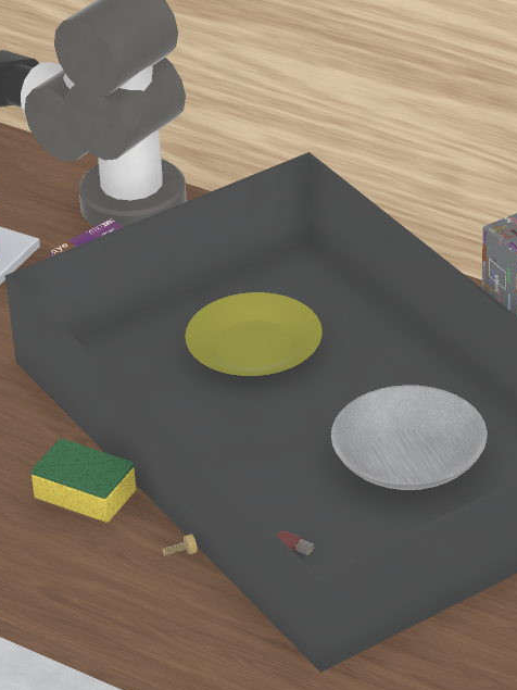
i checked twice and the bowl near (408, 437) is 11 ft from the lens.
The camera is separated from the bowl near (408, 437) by 11 ft.
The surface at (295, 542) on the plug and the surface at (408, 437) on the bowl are 0.8 ft apart.
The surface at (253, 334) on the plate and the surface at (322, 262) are 0.6 ft apart.
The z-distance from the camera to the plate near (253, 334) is 11.6 ft.
